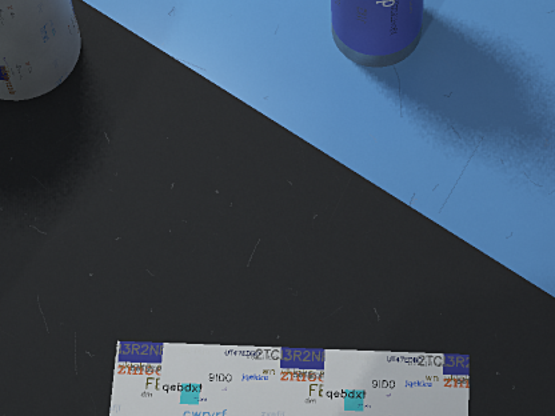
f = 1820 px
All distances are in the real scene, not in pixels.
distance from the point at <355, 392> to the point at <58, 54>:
0.282 m
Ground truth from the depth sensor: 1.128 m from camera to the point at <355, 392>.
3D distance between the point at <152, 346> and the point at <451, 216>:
0.21 m
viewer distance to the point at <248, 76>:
1.228 m
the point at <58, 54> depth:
1.195 m
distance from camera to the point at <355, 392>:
1.128 m
